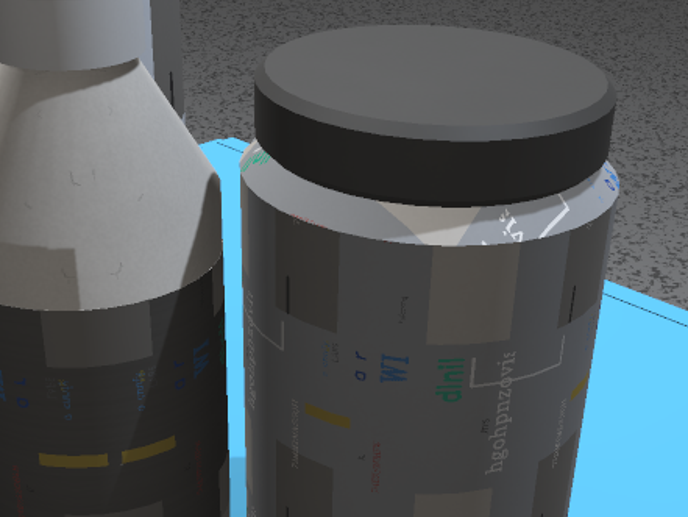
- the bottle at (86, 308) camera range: 0.215 m
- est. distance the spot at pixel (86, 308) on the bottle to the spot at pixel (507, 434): 0.085 m
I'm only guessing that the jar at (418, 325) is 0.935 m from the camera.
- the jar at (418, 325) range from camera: 0.202 m
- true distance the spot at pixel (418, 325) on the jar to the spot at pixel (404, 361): 0.008 m
